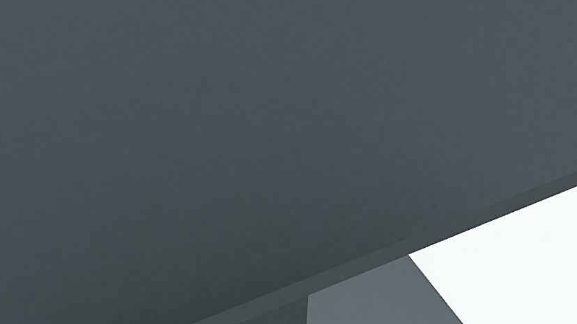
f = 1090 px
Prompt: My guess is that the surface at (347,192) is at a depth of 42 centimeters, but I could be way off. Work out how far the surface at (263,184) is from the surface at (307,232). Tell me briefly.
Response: Approximately 4 centimeters.

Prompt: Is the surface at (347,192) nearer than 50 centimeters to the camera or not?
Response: yes

